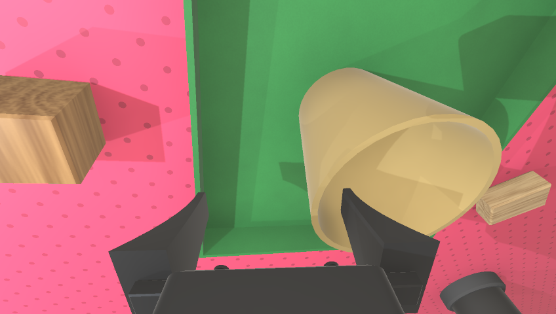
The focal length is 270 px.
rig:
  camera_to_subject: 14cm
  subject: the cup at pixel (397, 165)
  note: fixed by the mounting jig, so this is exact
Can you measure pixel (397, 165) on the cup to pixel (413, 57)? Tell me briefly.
Straight line: 5.7cm.

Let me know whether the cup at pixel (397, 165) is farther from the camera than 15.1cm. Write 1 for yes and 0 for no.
0

